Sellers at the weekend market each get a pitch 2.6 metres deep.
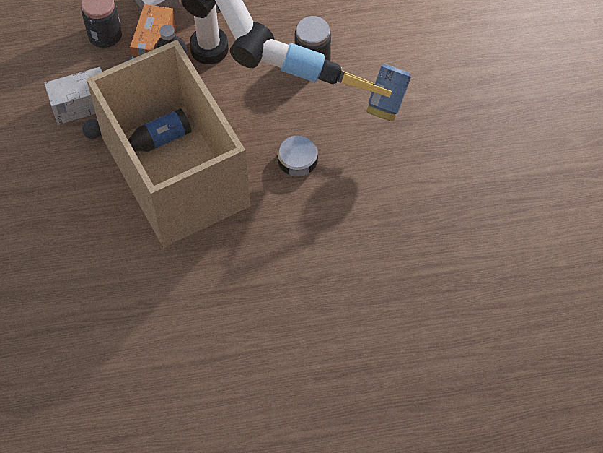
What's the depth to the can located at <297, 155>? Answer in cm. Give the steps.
Actual span ~ 8.3 cm
Edges: (278, 155), (317, 155)
Apparent span = 317 - 278 = 39 px
Focal length ~ 1260 px
Depth = focal length * actual span / apparent span = 1260 * 8.3 / 39 = 268.2 cm
